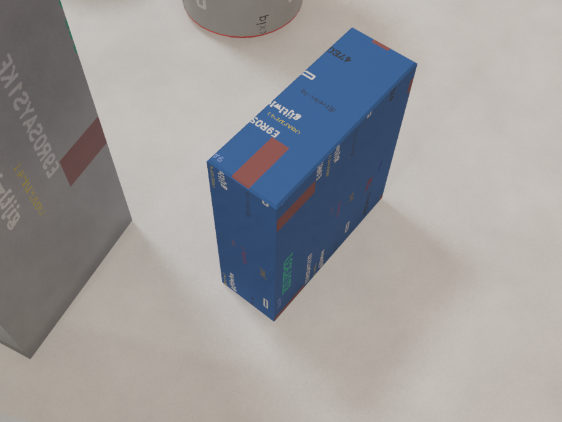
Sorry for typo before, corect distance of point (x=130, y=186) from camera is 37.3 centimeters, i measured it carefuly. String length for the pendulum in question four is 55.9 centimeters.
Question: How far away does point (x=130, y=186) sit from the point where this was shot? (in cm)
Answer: 37.3 centimeters

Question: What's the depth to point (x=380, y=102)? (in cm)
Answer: 27.1 centimeters

